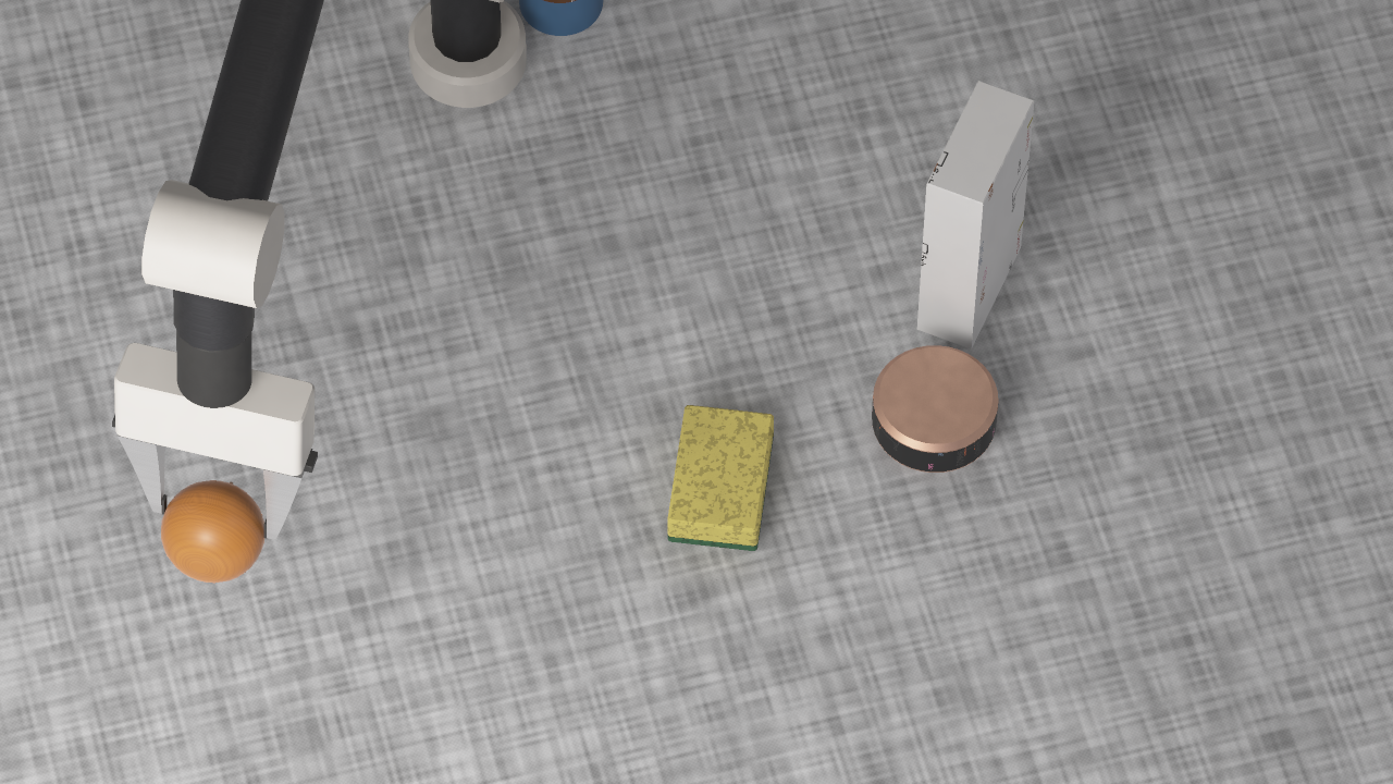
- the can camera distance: 13 feet
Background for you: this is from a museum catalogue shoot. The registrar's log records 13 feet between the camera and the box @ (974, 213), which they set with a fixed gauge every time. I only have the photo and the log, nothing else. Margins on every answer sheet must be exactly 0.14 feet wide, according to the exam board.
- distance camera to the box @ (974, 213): 13 feet
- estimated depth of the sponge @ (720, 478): 13 feet
